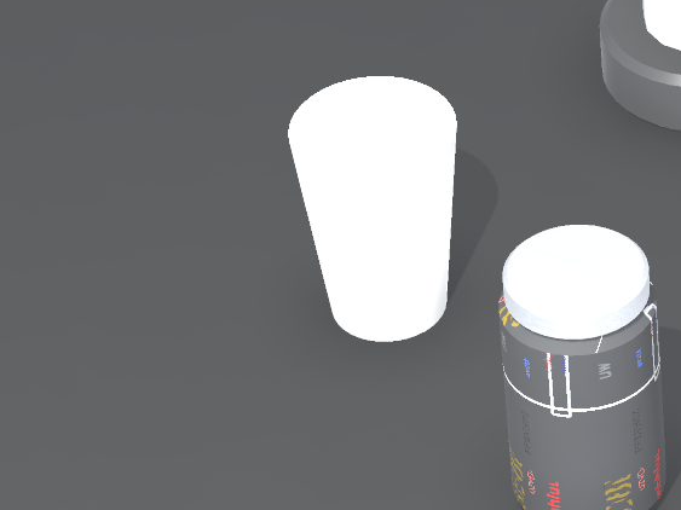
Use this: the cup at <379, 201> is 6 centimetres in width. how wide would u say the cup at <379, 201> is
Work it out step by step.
Physical size = 6.0 cm (as stated)
Answer: 6.0 cm
